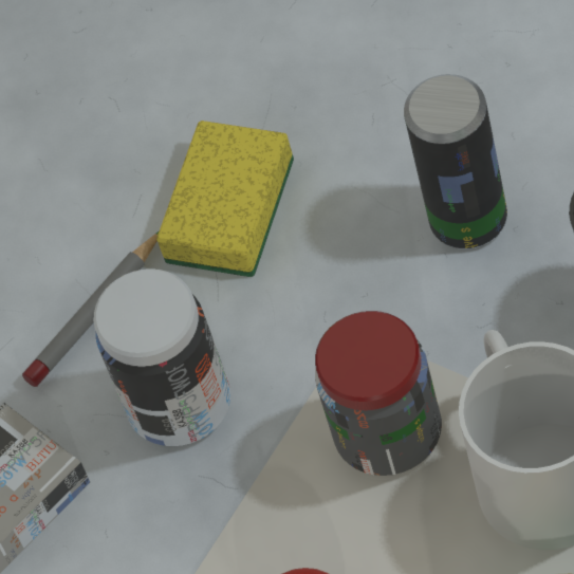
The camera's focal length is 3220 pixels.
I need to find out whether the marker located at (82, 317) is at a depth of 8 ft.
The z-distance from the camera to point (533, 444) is 7 ft.
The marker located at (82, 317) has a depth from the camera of 7 ft.
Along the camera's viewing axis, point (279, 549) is 7 ft out.
